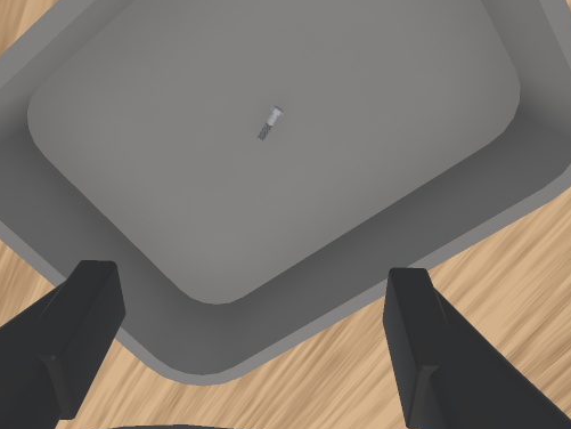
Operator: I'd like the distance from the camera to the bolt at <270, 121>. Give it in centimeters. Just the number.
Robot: 24.9
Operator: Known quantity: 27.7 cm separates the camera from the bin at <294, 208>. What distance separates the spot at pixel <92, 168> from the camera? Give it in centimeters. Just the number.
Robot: 26.6
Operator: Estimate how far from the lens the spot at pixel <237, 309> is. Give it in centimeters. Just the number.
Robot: 29.6
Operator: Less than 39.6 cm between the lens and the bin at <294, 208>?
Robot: yes
